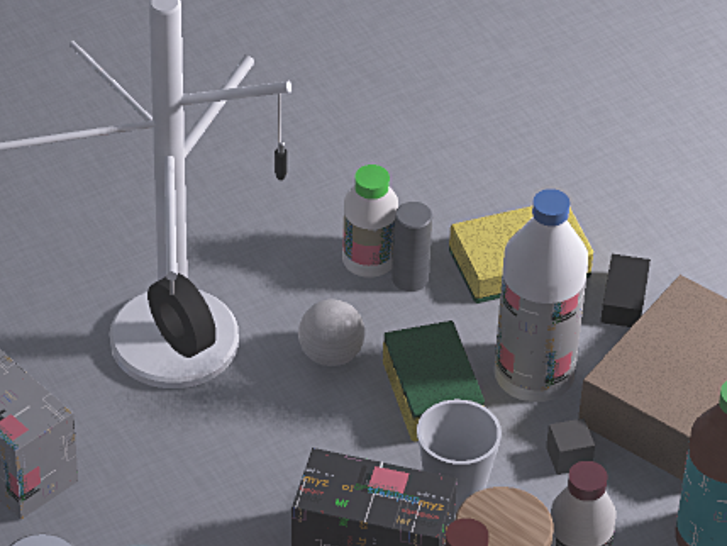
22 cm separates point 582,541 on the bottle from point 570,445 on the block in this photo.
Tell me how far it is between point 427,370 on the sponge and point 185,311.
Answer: 41 cm.
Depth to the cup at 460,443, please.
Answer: 333 cm.
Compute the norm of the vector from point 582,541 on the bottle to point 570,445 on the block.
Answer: 22 cm.
